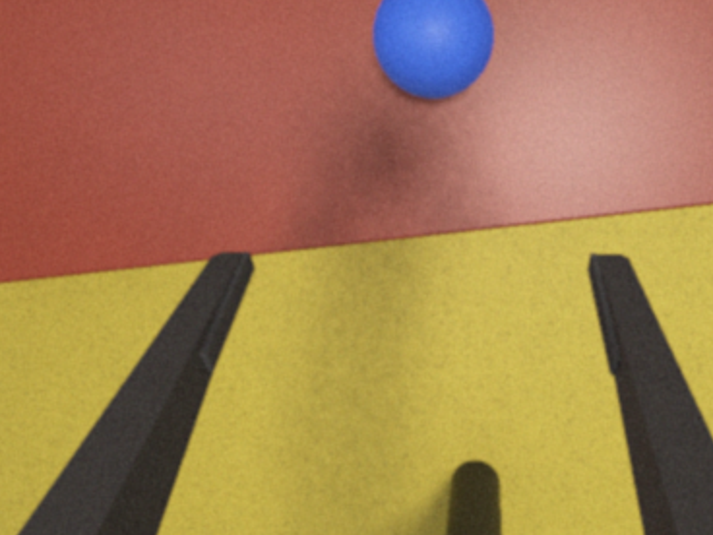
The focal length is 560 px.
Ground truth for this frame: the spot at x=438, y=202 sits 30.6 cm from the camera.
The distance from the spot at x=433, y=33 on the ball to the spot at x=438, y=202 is 9.9 cm.
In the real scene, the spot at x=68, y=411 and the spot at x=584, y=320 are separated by 96.8 cm, point to point.
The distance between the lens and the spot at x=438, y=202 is 30.6 cm.
